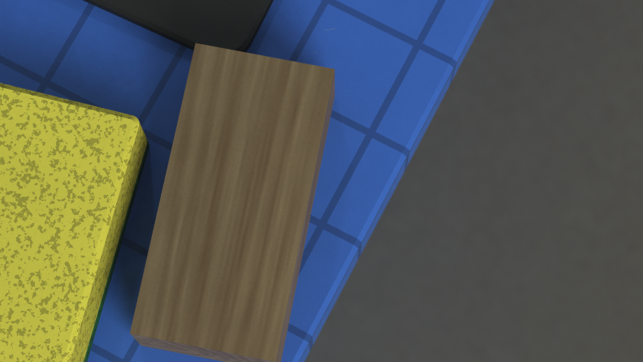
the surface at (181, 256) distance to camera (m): 0.555
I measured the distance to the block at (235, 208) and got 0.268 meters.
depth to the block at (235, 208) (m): 0.268
